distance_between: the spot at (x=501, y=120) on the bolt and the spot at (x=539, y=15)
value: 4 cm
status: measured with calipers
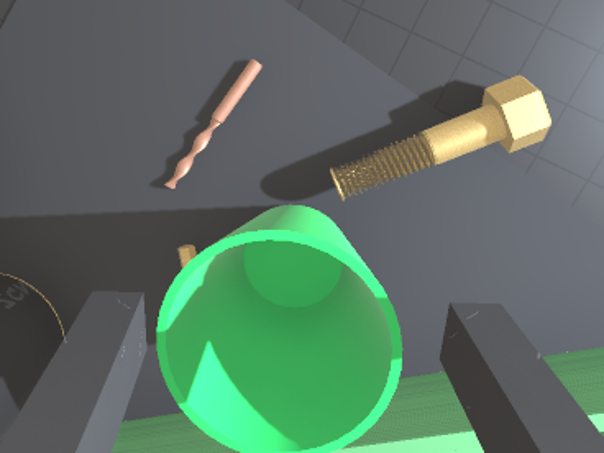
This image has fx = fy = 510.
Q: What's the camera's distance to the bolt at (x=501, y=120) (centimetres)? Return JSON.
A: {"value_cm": 16}
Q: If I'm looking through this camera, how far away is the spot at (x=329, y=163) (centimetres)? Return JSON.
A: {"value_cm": 18}
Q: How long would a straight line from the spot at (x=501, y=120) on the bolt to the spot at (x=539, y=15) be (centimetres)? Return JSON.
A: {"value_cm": 4}
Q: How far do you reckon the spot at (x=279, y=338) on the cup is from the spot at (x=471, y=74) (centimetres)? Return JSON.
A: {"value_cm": 11}
